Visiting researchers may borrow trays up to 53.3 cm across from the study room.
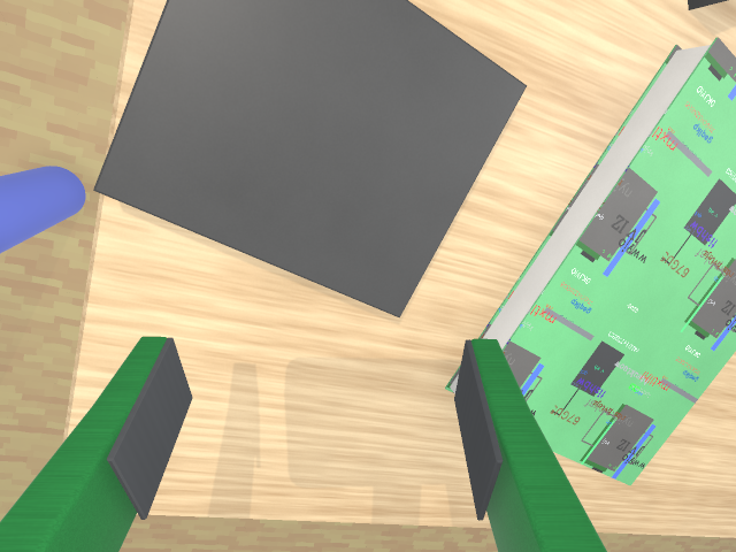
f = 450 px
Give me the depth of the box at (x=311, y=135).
The range from the camera to the box at (x=311, y=135) is 16 cm.
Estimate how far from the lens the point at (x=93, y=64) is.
The point at (x=93, y=64) has a depth from the camera of 74.5 cm.
